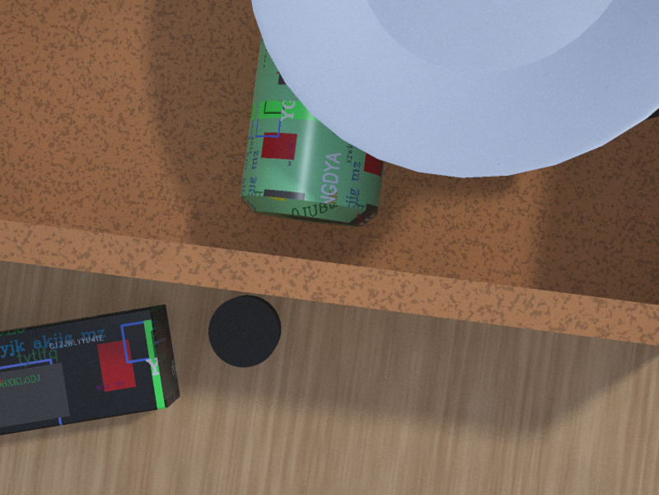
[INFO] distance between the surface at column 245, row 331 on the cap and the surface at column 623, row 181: 19.4 centimetres
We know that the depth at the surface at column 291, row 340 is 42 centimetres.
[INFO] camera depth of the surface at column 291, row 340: 42 centimetres
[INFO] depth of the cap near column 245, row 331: 40.1 centimetres
